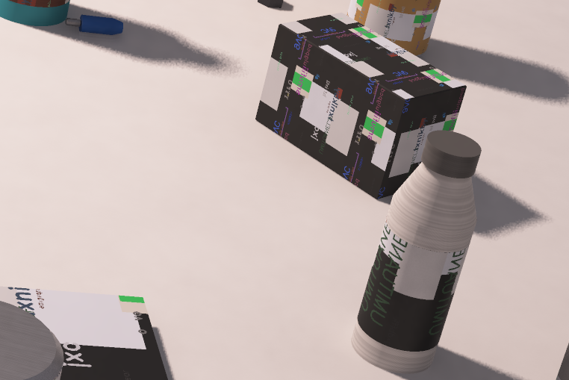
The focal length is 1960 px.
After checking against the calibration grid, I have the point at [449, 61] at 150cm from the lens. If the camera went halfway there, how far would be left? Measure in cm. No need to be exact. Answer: 75cm
